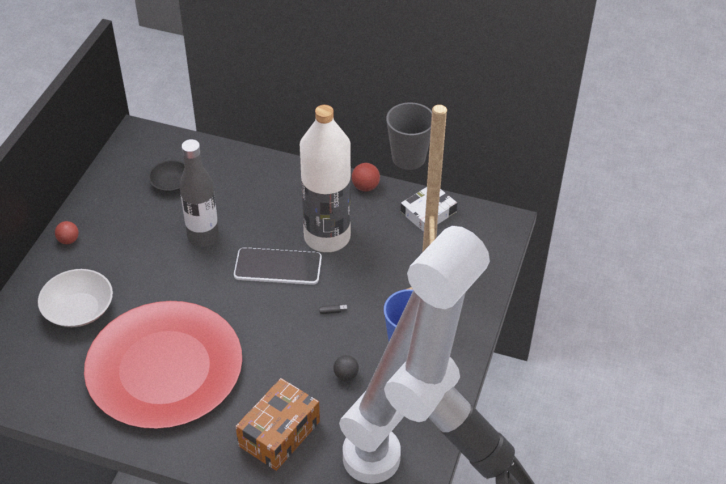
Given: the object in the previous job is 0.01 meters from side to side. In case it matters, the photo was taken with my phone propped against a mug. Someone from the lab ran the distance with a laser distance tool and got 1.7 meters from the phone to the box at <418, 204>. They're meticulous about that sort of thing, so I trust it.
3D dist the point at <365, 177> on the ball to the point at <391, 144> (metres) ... 0.22
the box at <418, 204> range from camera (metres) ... 1.7
